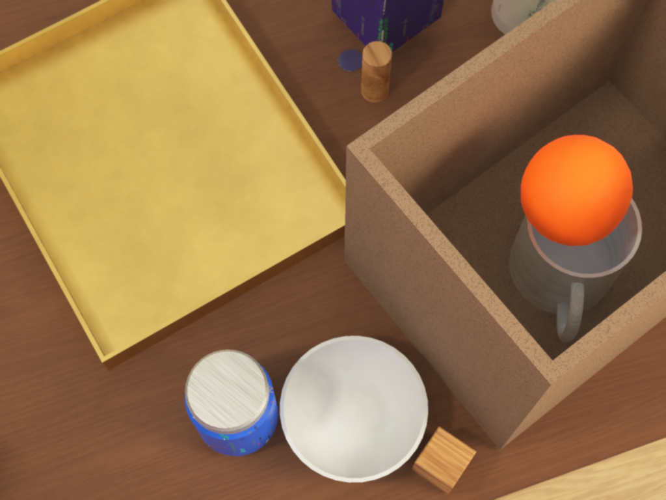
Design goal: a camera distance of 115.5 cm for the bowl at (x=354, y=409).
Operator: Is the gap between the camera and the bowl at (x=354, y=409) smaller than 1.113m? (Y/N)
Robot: Y
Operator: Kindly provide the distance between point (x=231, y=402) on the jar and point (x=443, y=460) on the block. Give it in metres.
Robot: 0.17
